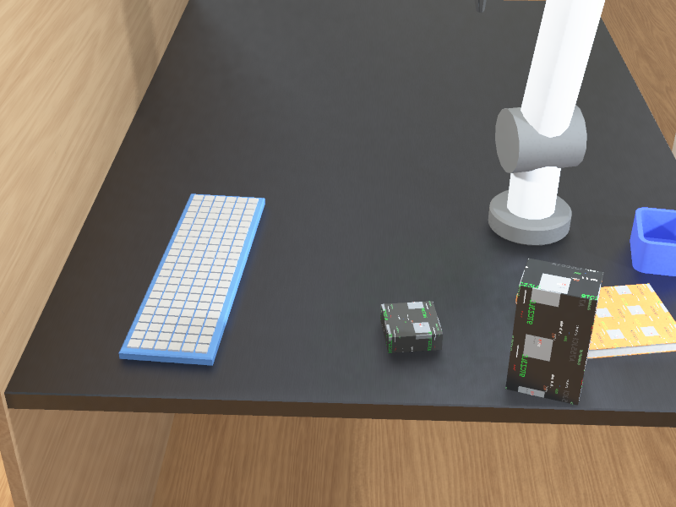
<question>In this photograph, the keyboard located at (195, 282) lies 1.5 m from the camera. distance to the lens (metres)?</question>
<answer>1.5 m</answer>
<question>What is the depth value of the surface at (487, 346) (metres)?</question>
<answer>Roughly 1.4 m</answer>
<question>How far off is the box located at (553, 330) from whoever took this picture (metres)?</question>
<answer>Roughly 1.25 m</answer>
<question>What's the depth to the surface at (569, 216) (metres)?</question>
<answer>Roughly 1.63 m</answer>
